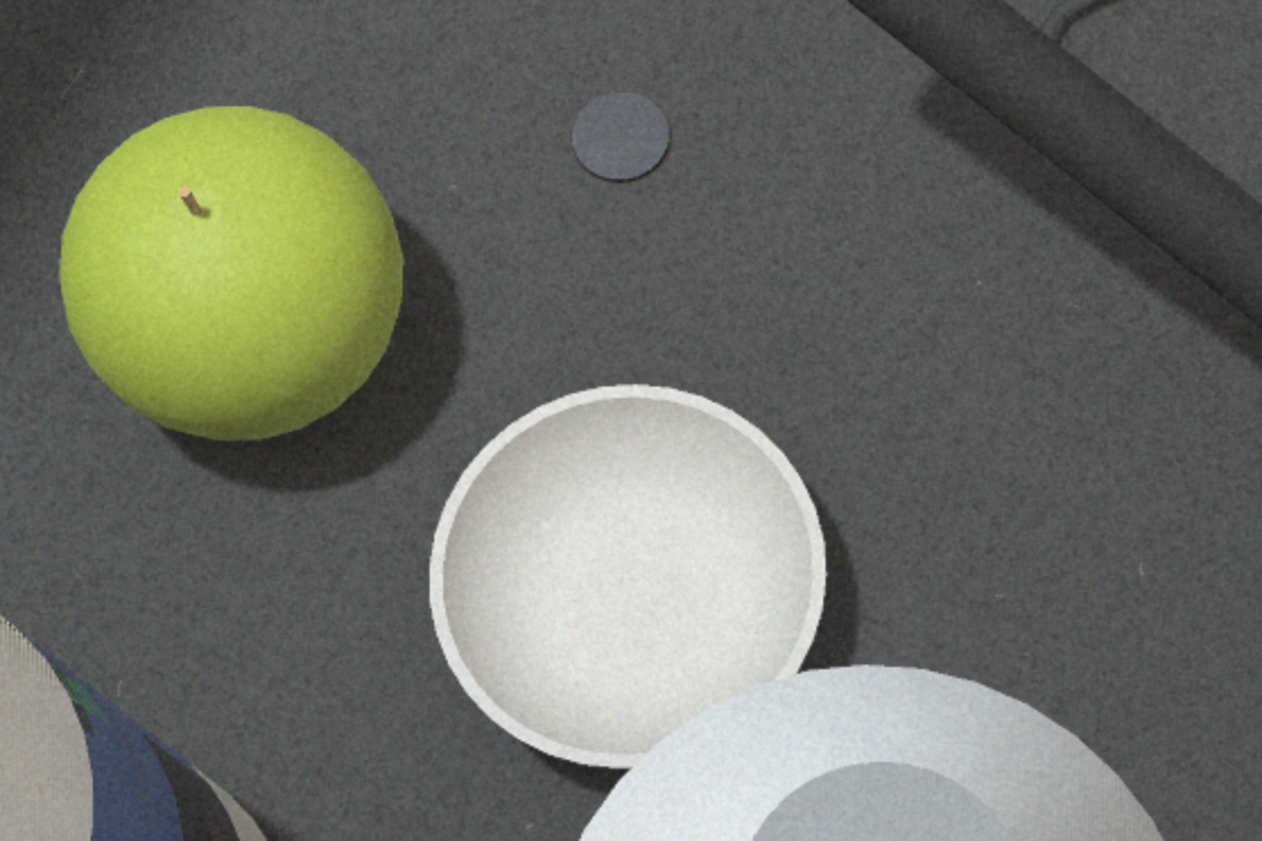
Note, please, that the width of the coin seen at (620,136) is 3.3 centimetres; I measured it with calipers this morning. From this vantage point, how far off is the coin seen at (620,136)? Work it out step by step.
Physical size = 3.3 cm (your figure)
Edge pixels: (573, 136), (668, 136)
Size in pixels = 668 − 573 = 95 px
Focal length ≈ 2450 px
Depth = focal length × physical size / size in pixels = 2450 × 3.3 / 95 = 85.1 cm
